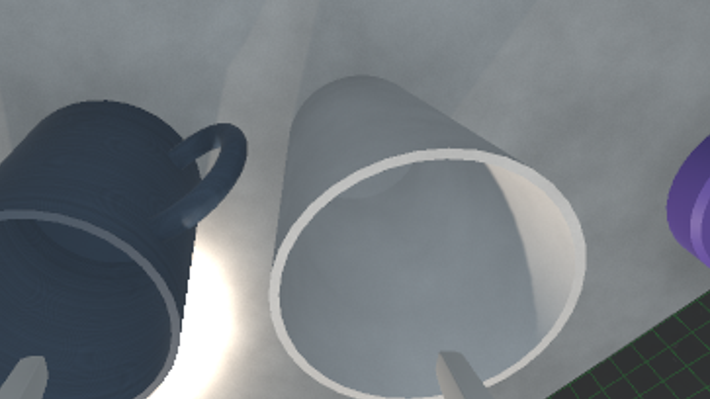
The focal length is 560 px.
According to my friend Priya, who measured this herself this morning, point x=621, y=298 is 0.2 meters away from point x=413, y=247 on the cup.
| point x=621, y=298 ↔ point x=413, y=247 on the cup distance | 0.2 meters |
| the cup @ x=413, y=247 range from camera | 0.31 meters |
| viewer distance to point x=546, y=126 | 0.36 meters |
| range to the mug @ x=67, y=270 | 0.32 meters |
